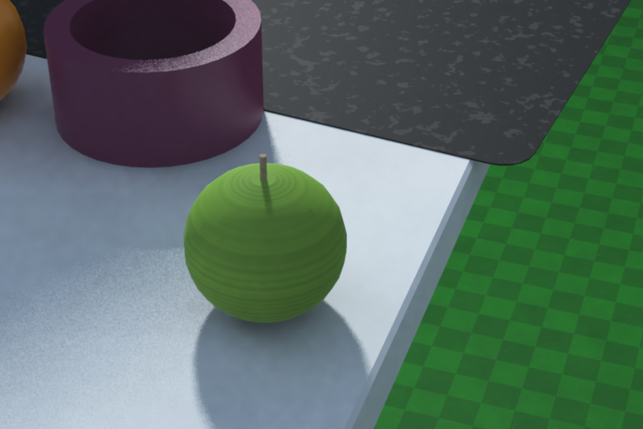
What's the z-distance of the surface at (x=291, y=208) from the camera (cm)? Its depth is about 46.3cm.
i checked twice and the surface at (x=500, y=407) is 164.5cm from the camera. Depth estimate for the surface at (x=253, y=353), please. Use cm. That's 47.8cm.
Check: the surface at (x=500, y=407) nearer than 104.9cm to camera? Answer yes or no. No.
